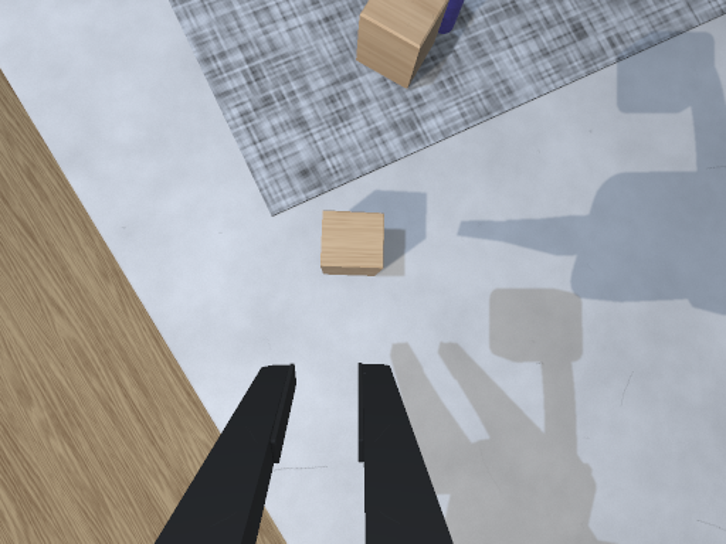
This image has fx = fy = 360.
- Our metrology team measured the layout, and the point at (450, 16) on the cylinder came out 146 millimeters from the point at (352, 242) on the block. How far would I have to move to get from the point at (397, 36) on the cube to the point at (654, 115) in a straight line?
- about 169 millimeters
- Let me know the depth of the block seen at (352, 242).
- about 159 millimeters
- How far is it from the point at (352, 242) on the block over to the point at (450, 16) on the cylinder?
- 146 millimeters
